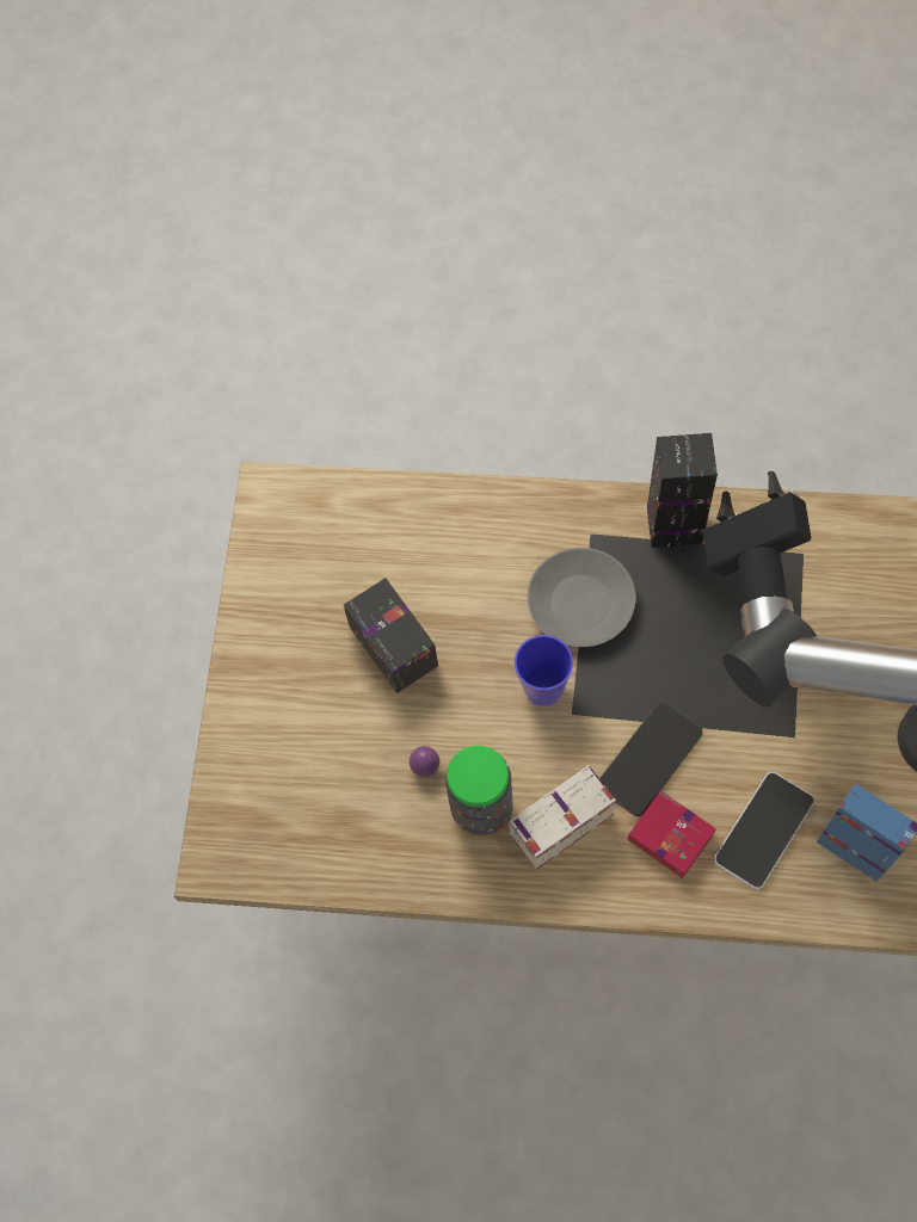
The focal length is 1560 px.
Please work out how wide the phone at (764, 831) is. Roughly 0.07 m.
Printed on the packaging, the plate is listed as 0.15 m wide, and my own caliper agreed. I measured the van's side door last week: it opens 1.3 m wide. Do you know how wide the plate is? 0.15 m.
